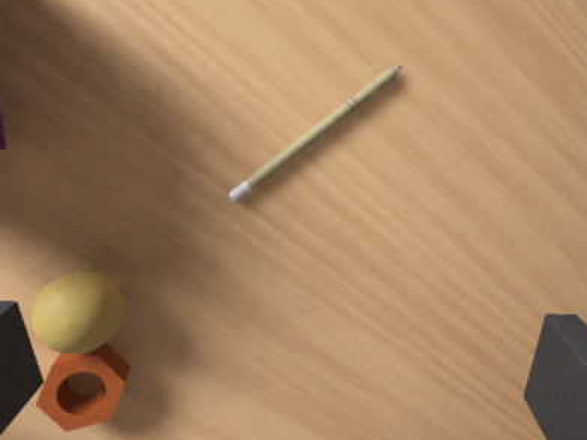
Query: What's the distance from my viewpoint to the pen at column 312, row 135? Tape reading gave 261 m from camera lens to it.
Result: About 261 millimeters, going by the photo. Is 261 m a typo?
